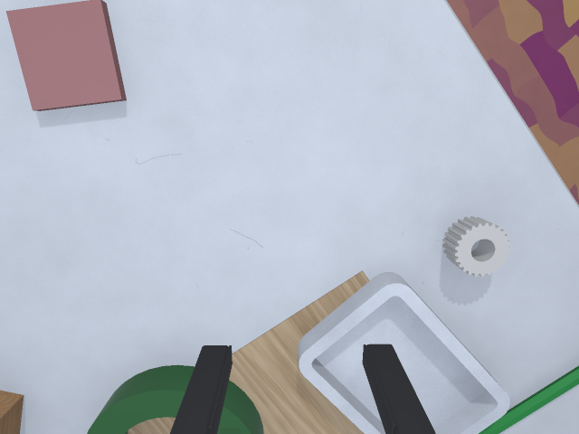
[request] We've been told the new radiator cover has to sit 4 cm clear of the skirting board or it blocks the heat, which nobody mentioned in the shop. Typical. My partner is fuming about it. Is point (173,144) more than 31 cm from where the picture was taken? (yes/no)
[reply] no
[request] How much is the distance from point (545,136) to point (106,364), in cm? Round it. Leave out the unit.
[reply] 94
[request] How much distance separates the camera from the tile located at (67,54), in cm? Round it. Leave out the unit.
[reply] 19
